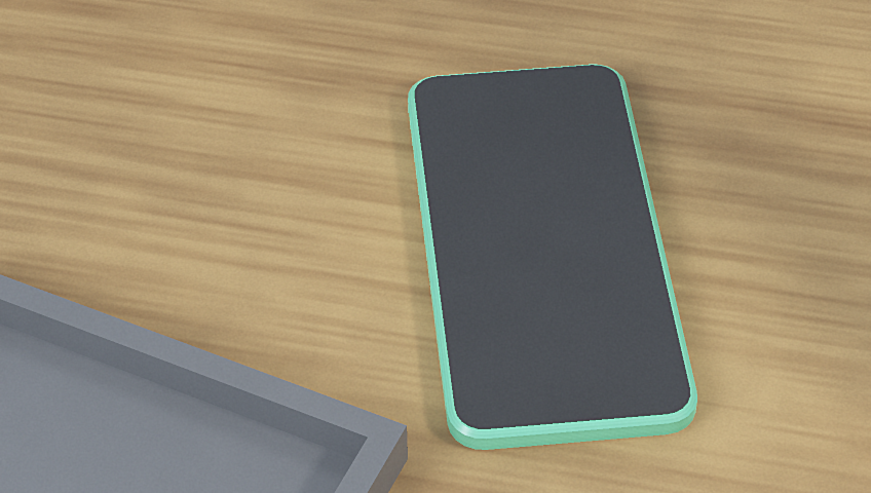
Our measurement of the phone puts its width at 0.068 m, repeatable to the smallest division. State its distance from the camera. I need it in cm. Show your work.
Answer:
True span ≈ 6.8 cm (your figure)
Opposite edges: (429, 270), (661, 241)
Span in the image = √((661 - 429)² + (270 - 241)²) = 234 px
Focal length ≈ 2000 px
Distance from the camera = focal length × true span / span in the image = 2000 × 6.8 / 234 = 58.1 cm
